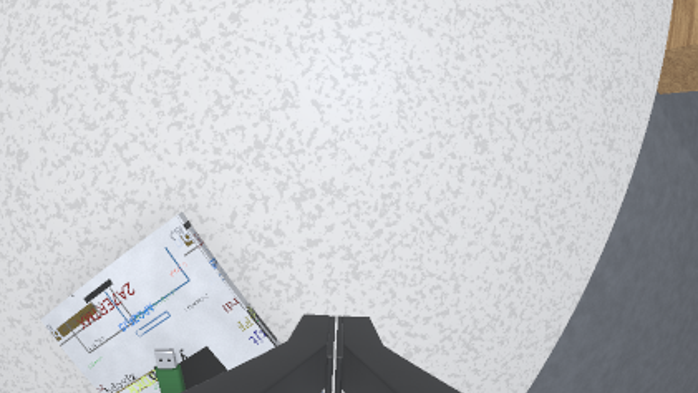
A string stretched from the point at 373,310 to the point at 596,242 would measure 0.201 metres.
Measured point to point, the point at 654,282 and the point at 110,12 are 2.008 metres apart.
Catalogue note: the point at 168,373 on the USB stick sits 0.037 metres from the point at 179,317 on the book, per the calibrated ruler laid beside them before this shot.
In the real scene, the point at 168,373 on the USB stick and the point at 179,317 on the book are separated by 0.037 metres, point to point.
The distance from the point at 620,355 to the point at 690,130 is 1.098 metres.
